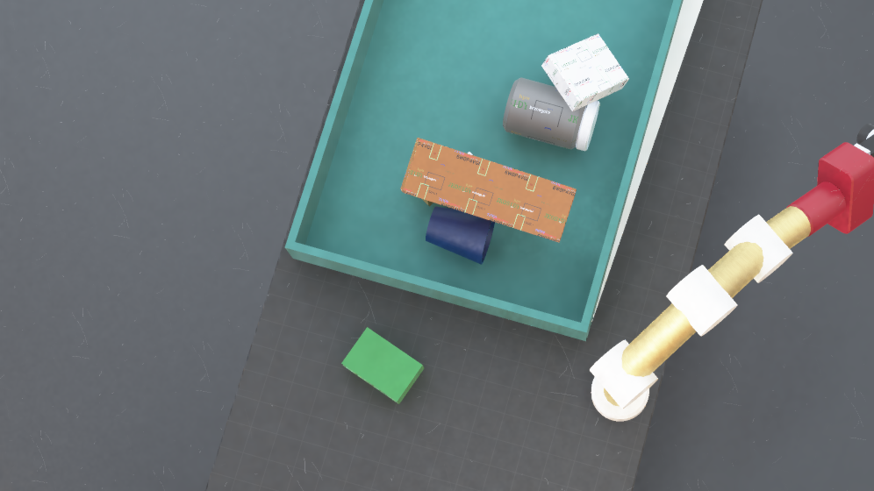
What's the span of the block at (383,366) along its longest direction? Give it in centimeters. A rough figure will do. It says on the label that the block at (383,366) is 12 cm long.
12 cm.
